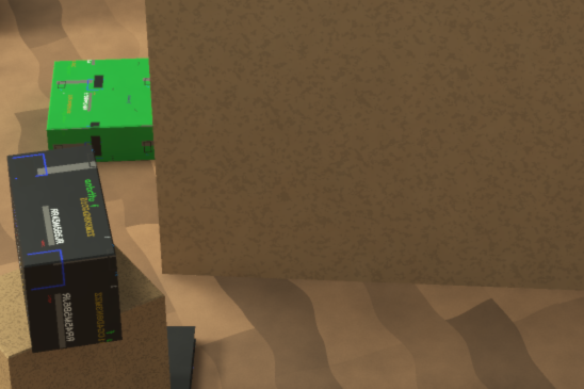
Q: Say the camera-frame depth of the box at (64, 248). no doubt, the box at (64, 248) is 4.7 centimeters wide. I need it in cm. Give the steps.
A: True size = 4.7 cm (given)
Edge pixels: (18, 254), (112, 240)
Size in the image = √((112 - 18)² + (254 - 240)²) = 95 px
Focal length ≈ 2240 px
Distance from the camera = focal length · true size / size in the image = 2240 · 4.7 / 95 = 110.8 cm
